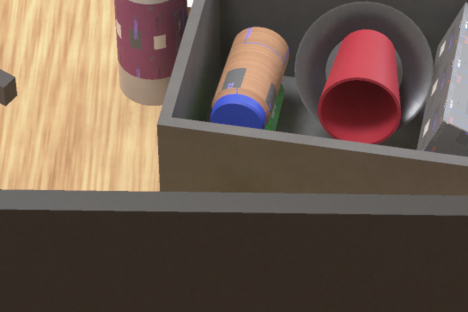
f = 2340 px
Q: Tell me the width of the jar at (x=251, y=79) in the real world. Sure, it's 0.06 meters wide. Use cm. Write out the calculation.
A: Actual size ~ 6.0 cm (as stated)
No estimate is needed, so the answer is 6.0 cm.
